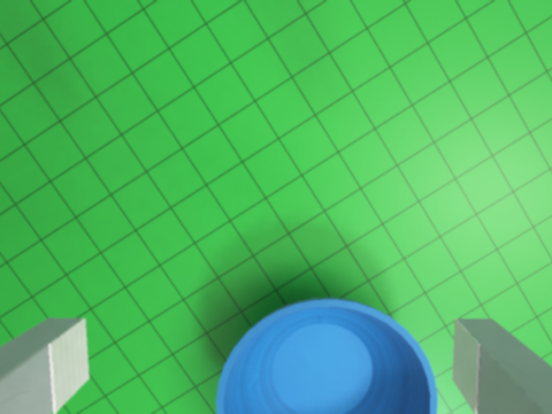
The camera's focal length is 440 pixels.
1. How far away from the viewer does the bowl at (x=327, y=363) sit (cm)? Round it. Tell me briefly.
That's 21 centimeters.
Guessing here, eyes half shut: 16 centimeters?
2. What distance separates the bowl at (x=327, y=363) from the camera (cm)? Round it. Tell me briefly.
The camera is 21 centimeters from the bowl at (x=327, y=363).
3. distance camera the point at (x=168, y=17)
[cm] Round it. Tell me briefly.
About 20 centimeters from the camera.
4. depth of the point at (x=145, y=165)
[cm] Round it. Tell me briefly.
21 centimeters, roughly.
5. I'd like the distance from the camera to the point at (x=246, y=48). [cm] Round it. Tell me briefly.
I'd estimate 20 centimeters.
